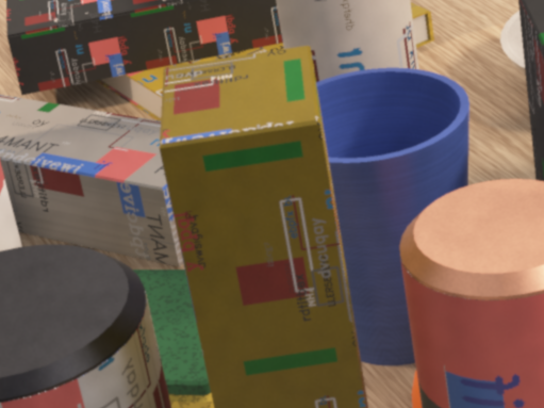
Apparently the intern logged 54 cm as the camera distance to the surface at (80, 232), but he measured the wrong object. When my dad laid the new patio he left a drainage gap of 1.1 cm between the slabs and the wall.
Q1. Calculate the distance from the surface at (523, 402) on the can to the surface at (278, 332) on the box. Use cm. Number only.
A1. 6.4

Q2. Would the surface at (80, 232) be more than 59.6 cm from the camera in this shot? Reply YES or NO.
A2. YES

